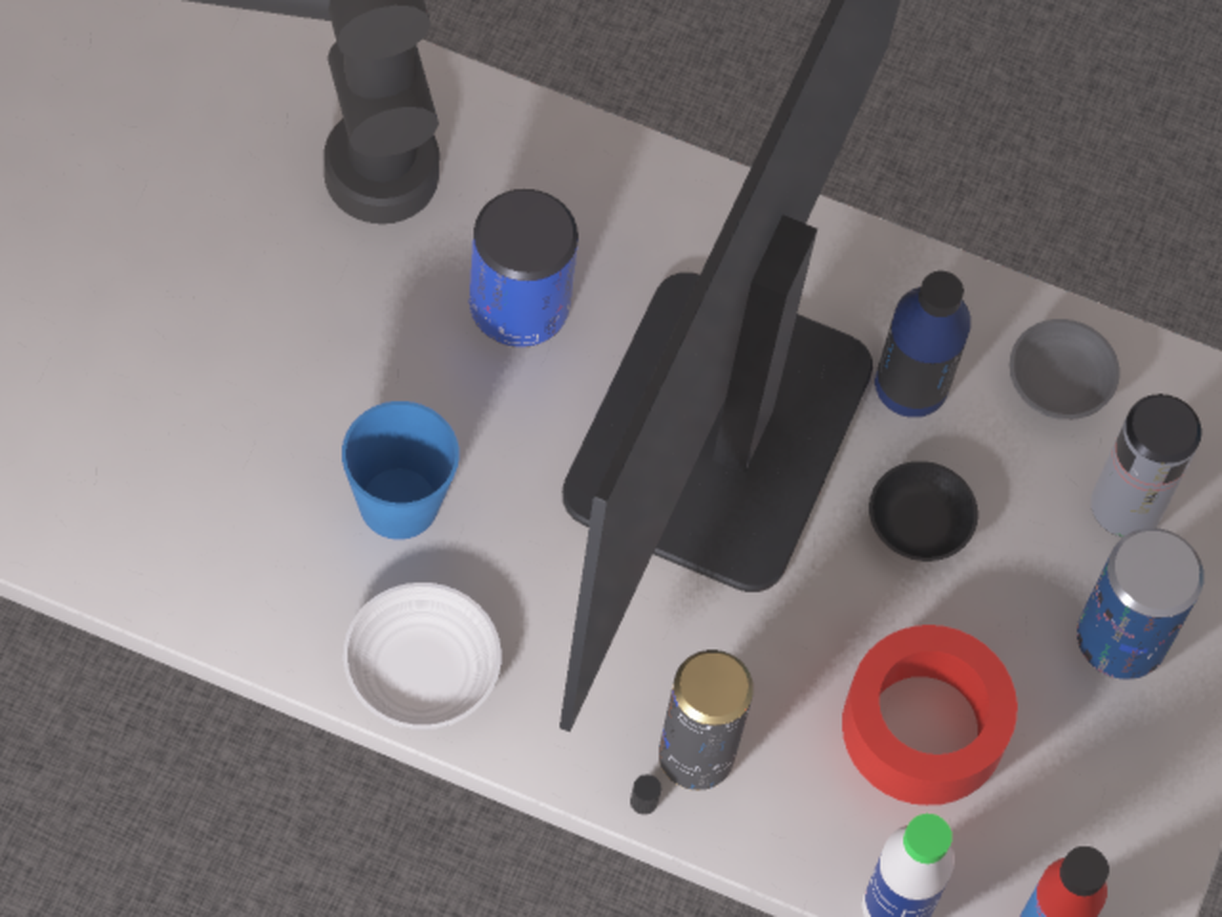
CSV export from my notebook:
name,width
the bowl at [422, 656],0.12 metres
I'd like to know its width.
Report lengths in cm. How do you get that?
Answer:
Real size ~ 12.0 cm (as stated)
So the width is 12.0 cm.
